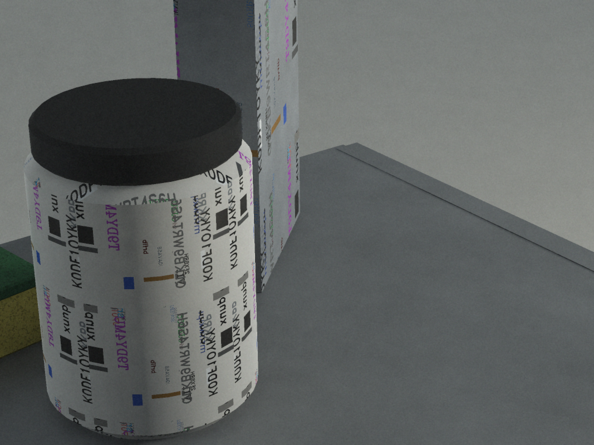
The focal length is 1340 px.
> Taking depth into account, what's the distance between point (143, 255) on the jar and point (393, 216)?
0.256 m.
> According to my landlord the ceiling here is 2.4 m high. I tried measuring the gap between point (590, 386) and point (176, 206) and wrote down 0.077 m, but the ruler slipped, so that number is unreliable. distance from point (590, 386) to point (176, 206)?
0.201 m.
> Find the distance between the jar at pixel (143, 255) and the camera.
0.496 m.
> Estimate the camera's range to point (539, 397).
0.562 m.
